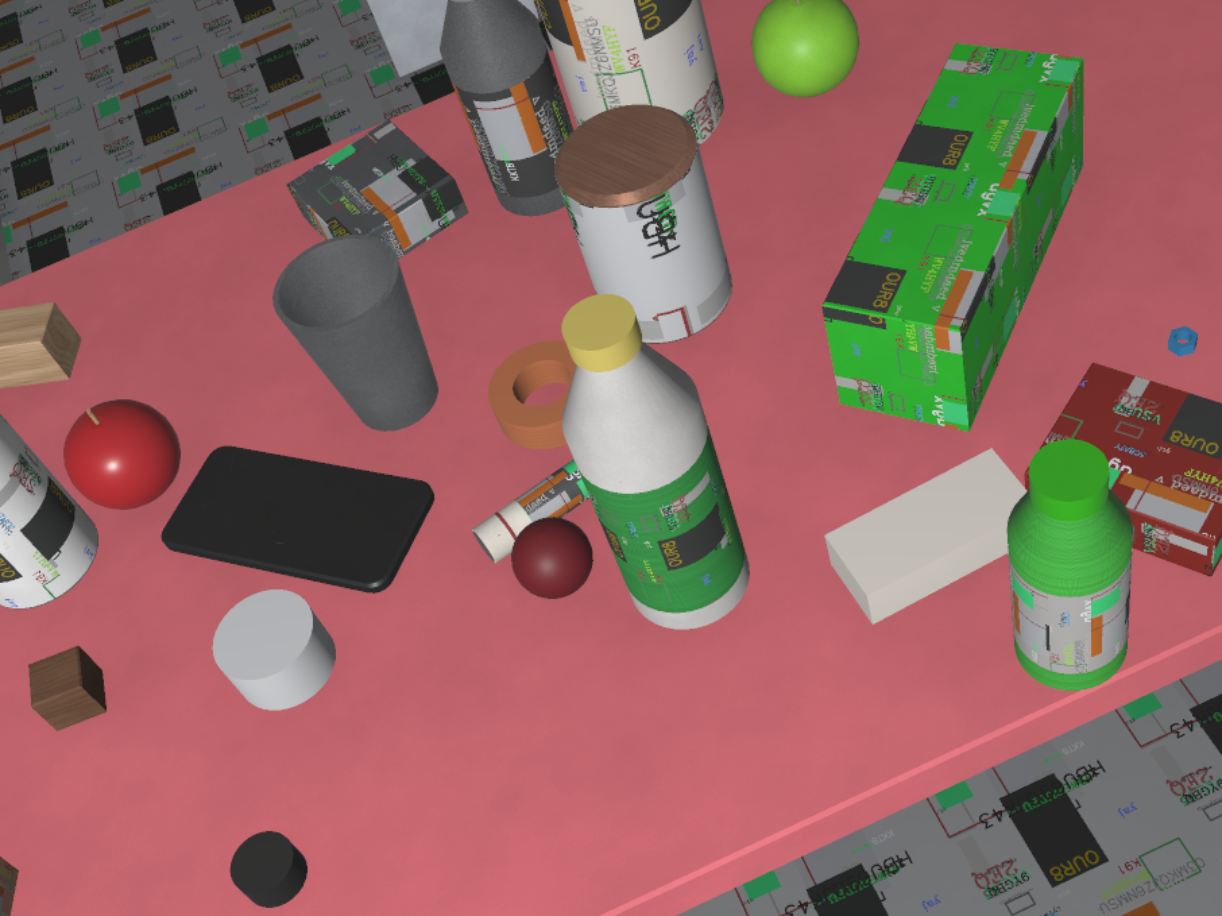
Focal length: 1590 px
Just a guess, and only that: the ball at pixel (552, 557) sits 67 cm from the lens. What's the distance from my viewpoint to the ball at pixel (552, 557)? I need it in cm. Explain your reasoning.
Physical size ≈ 3.9 cm
Opposite edges: (511, 557), (592, 557)
Size in the image = 592 - 511 = 81 px
Depth = focal length * physical size / size in the image = 1590 * 3.9 / 81 = 76.6 cm
